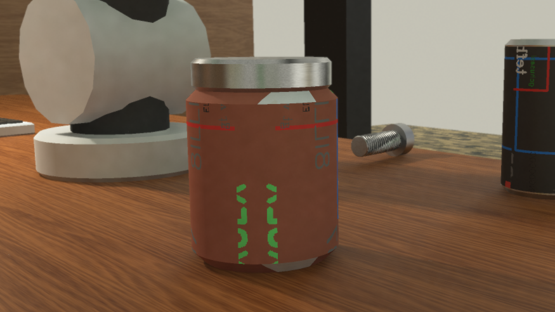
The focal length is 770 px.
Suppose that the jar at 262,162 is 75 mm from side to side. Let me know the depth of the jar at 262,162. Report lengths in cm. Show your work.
True size = 7.5 cm (as stated)
Edge pixels: (188, 165), (337, 163)
Apparent size = √((337 − 188)² + (165 − 163)²) = 149 px
Depth = focal length × true size ÷ apparent size = 770 × 7.5 ÷ 149 = 38.8 cm
